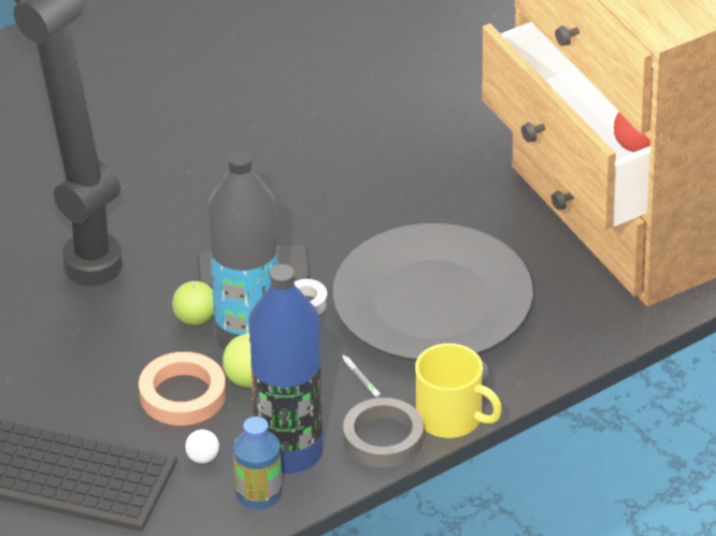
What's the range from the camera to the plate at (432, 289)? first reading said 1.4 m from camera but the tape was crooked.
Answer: approximately 5.34 m
